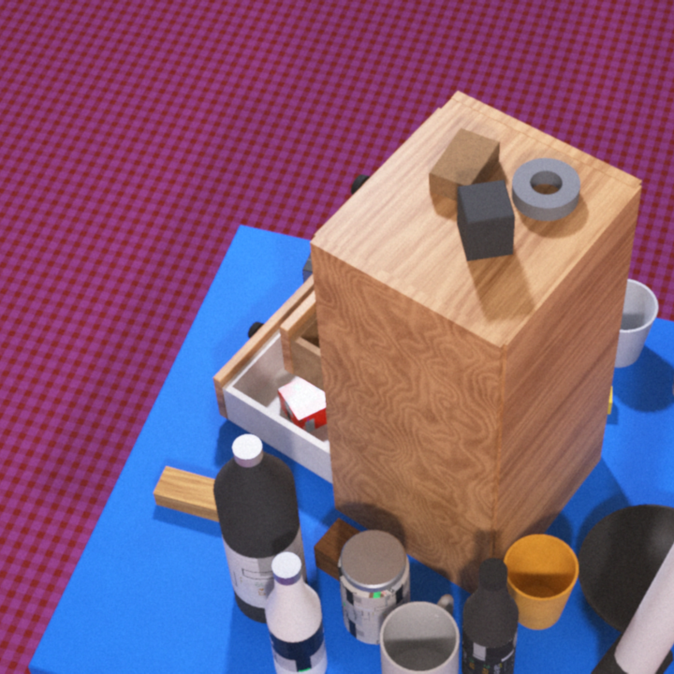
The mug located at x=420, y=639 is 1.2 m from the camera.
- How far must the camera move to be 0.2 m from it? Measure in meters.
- 1 m
